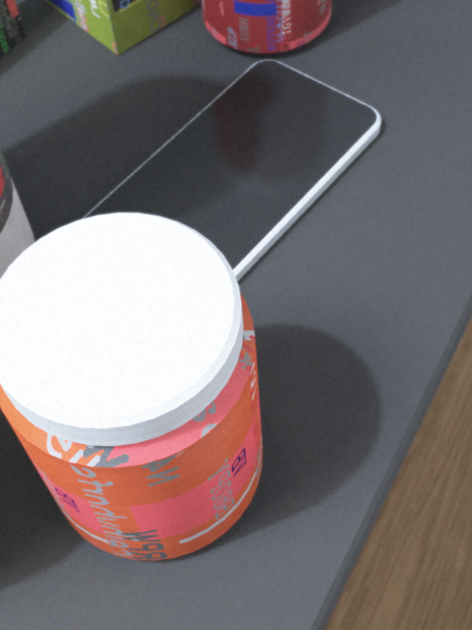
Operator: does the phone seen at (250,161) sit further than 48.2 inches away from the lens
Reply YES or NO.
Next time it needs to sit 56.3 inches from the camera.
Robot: NO
